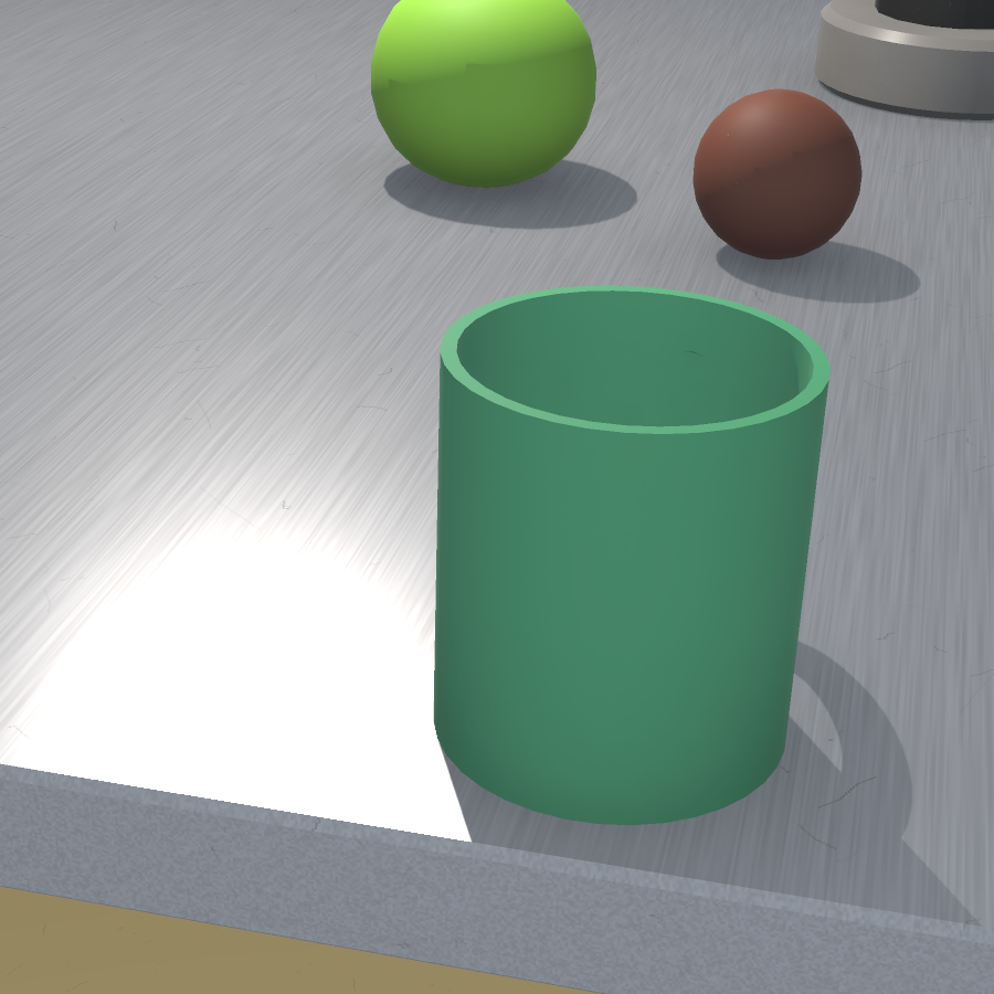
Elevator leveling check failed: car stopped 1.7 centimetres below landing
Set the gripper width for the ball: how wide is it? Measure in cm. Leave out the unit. 5.5
